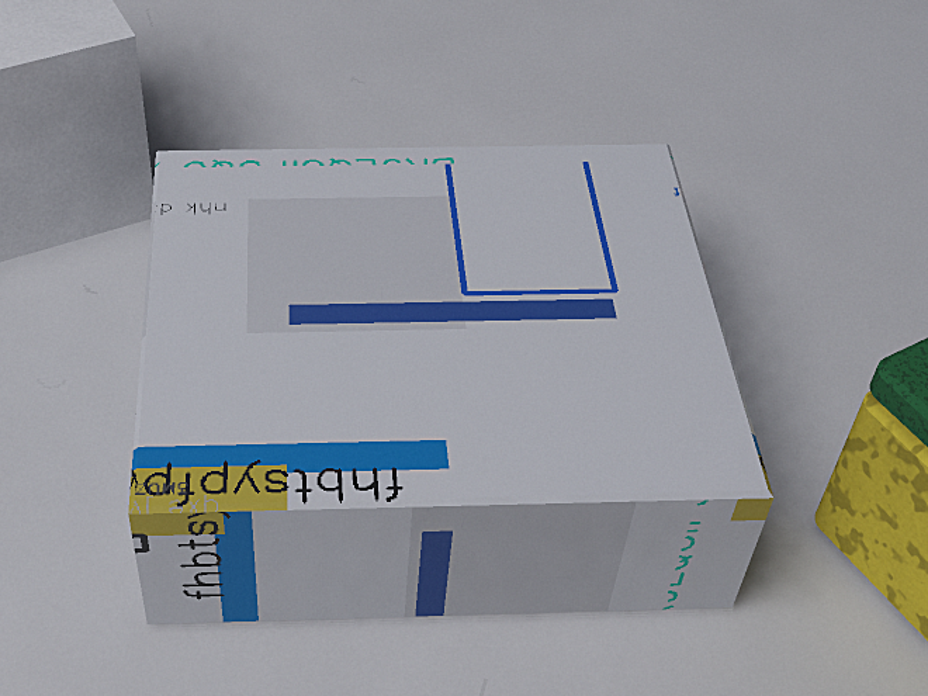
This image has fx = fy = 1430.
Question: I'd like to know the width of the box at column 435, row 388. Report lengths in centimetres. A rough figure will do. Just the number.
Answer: 9

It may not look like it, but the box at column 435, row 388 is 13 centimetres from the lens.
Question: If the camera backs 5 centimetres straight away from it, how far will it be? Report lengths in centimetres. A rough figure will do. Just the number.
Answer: 18

